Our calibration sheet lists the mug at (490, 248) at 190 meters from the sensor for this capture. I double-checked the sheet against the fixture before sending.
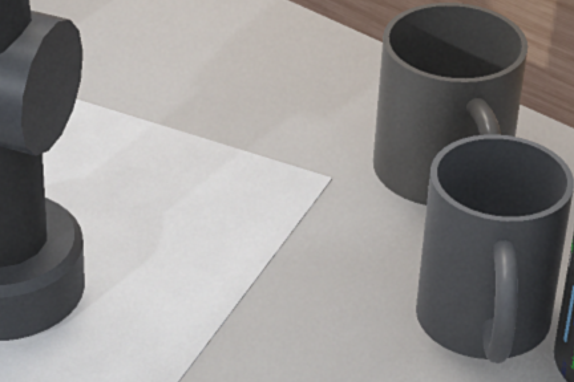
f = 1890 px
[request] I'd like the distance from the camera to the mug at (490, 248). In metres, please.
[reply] It looks closer to 0.86 meters, so I'd double-check that 190 meters.
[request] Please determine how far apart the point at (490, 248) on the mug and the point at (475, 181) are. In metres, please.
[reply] ~0.061 meters.
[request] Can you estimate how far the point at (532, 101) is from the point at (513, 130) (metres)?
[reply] ~0.216 meters.
